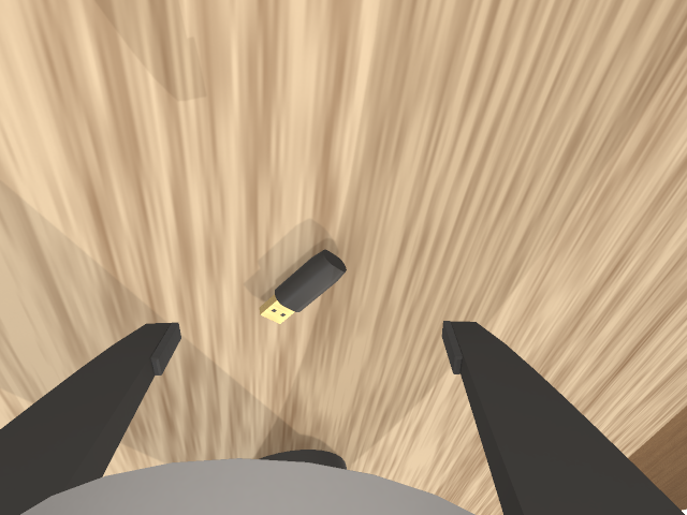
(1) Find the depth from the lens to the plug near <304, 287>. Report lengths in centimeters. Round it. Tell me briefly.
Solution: About 20 cm.
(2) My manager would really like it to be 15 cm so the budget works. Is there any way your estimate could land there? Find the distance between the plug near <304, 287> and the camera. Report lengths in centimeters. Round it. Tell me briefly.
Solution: Looks like 20 cm.
